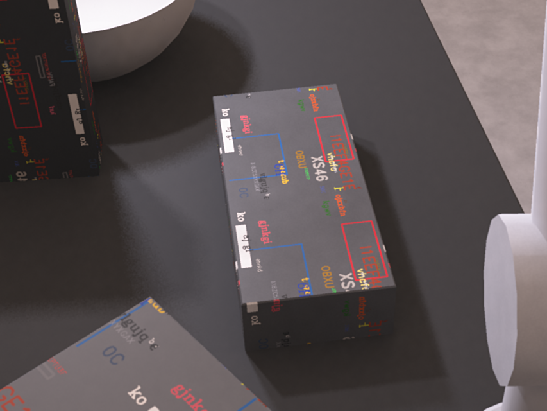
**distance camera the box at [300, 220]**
Close to 59.4 cm.

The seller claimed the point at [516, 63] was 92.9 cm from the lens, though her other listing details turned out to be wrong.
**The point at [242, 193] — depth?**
It's roughly 61.3 cm from the lens.

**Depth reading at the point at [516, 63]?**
223.9 cm from the camera.

